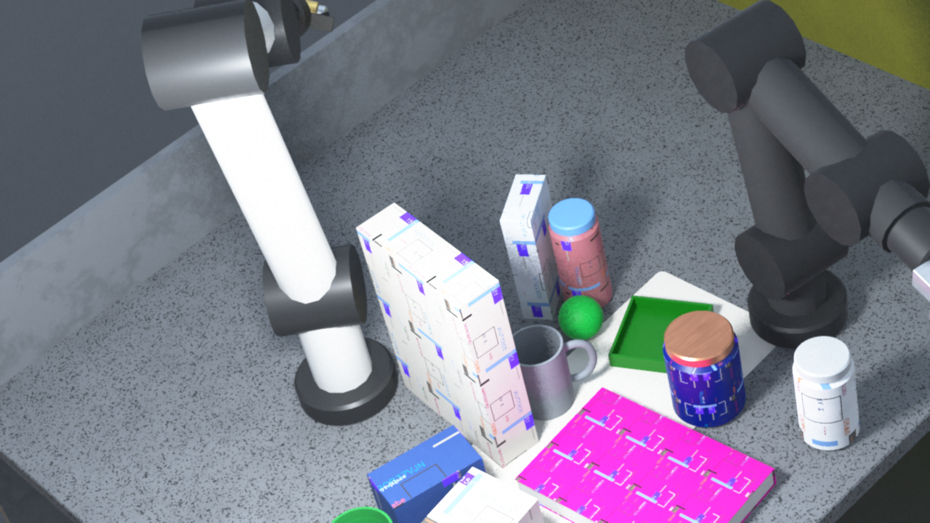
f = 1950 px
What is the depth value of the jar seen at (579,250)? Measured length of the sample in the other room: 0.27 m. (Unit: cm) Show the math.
Actual size ≈ 12.9 cm
Endpoints: (568, 199), (587, 295)
Size in pixels = √((587 - 568)² + (295 - 199)²) = 98 px
Depth = focal length · actual size / size in pixels = 1950 · 12.9 / 98 = 256.7 cm
